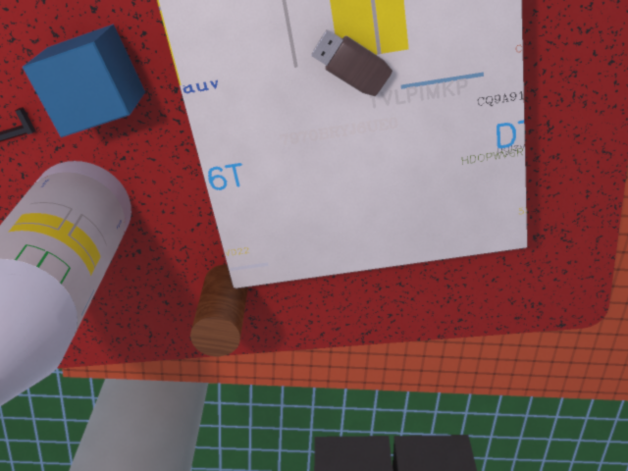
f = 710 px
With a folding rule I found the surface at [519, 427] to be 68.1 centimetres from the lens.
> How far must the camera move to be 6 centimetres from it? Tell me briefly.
It works out to 62.1 centimetres.
